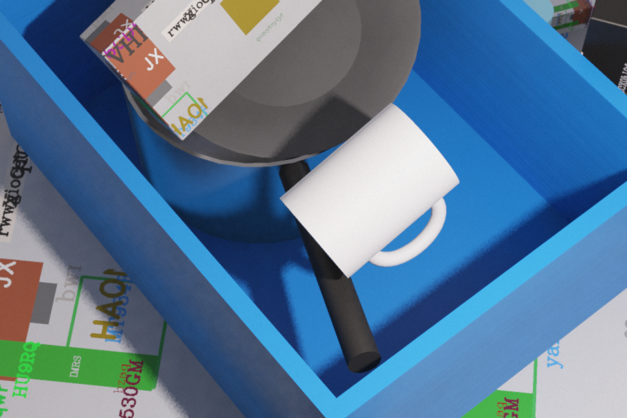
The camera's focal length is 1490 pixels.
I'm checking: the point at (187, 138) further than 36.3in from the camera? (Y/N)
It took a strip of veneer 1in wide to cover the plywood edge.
Y.
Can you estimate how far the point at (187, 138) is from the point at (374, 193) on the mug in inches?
11.6in.
